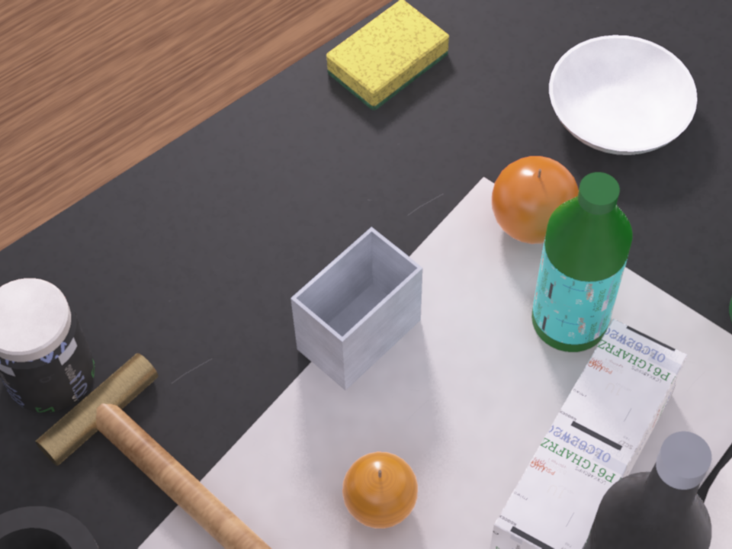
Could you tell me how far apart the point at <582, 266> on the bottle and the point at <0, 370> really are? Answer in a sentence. It's about 470 mm.
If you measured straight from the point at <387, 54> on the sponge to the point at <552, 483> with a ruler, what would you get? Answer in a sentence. I get 480 mm.
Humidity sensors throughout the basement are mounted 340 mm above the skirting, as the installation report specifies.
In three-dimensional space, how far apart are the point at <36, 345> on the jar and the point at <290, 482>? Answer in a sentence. That's roughly 230 mm.
